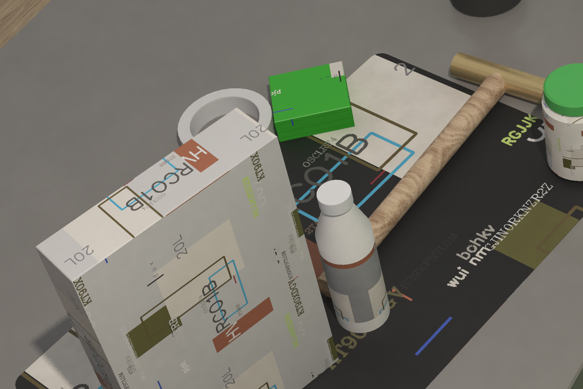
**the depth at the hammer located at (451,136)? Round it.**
about 57 inches

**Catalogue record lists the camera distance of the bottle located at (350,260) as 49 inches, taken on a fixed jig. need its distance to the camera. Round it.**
49 inches

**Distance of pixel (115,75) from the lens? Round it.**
about 65 inches

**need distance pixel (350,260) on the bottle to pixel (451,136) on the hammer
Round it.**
about 10 inches

